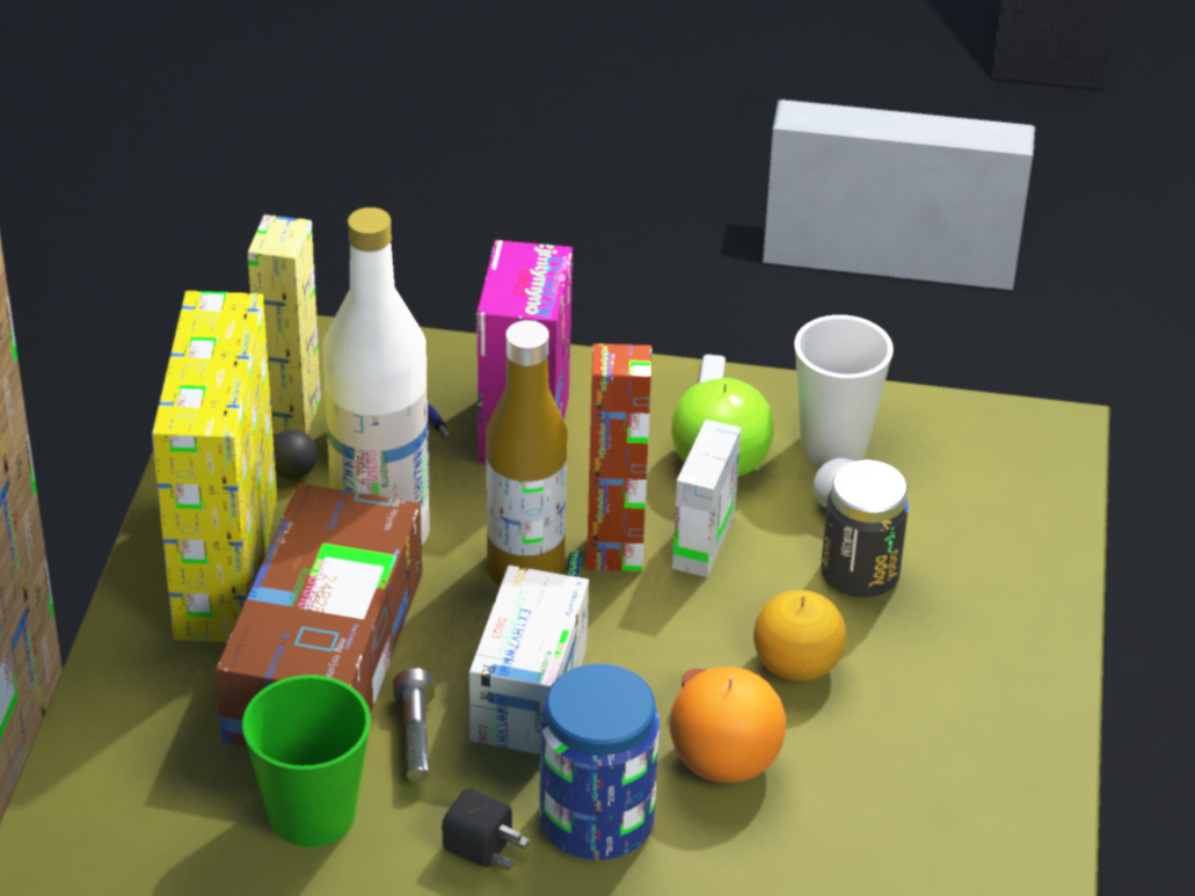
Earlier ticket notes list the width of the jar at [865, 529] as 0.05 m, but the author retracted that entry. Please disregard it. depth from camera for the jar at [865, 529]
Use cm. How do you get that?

True span ≈ 5.8 cm
Opposite edges: (825, 524), (904, 533)
Span in the image = √((904 - 825)² + (533 - 524)²) = 80 px
Focal length ≈ 2830 px
Depth = focal length · true span / span in the image = 2830 · 5.8 / 80 = 205.2 cm
